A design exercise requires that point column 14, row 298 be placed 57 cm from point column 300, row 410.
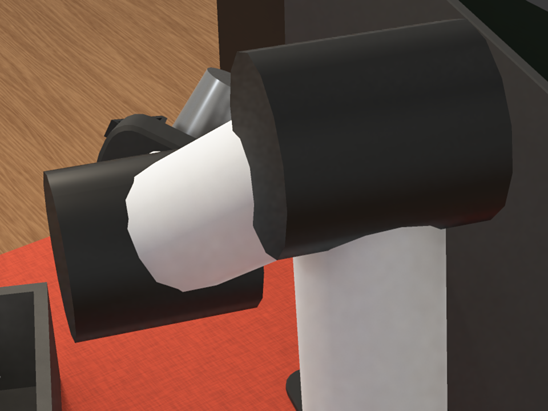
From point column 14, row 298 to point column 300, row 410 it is 29.5 cm.
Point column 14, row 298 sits 135.3 cm from the camera.
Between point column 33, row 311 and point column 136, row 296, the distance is 59.2 cm.
